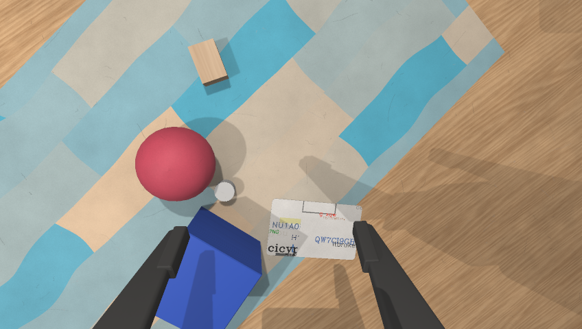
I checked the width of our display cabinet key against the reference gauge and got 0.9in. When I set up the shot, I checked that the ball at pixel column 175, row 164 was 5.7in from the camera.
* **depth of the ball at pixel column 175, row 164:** 5.7in
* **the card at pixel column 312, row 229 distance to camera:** 8in
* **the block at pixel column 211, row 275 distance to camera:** 5.9in
